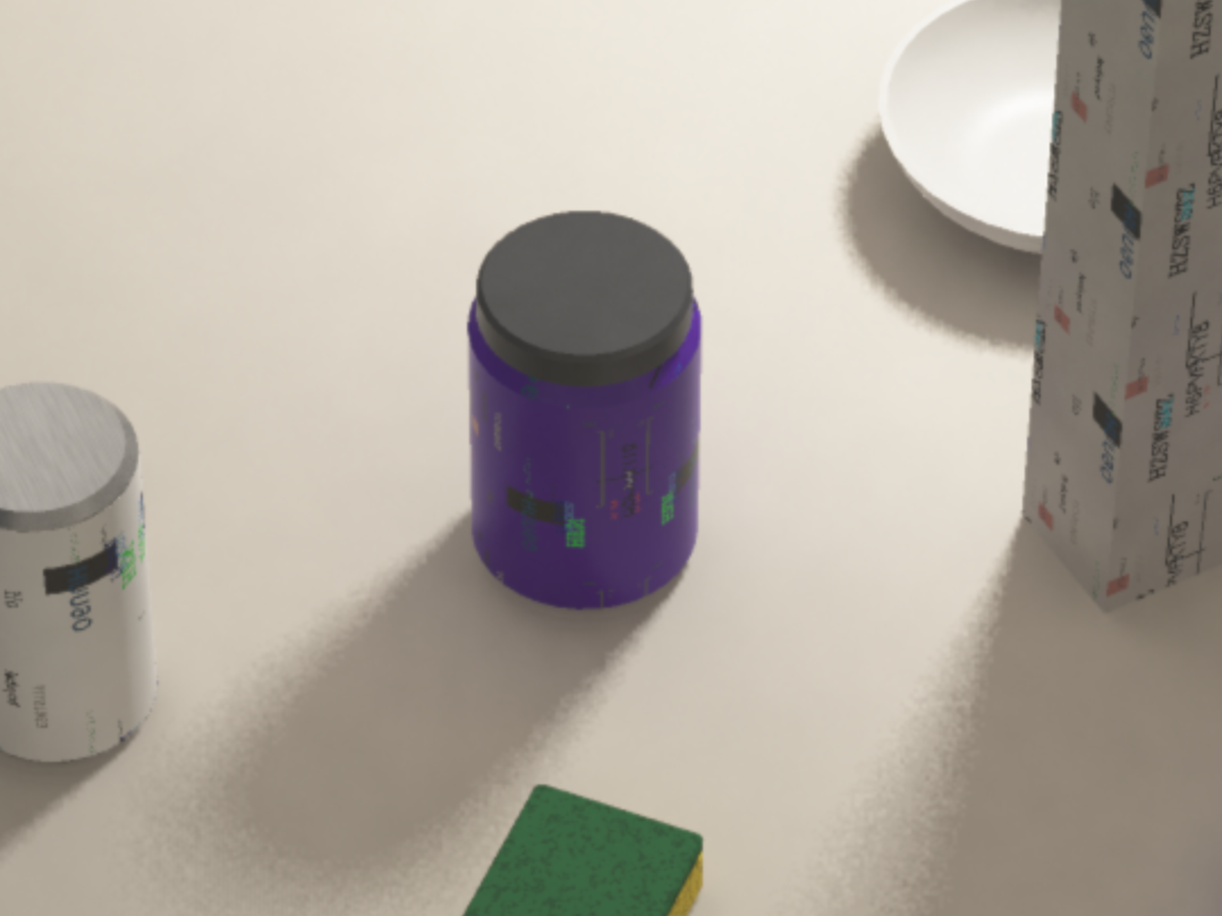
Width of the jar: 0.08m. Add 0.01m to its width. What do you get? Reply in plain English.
Going by the figure you gave, it's 0.09m.
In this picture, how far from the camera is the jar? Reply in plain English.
The jar has a depth from the camera of 2.03m.
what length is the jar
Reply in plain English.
The true length of the jar, not its pixel size, is 0.14m.
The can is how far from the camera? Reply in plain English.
The can is at a depth of 1.98m.
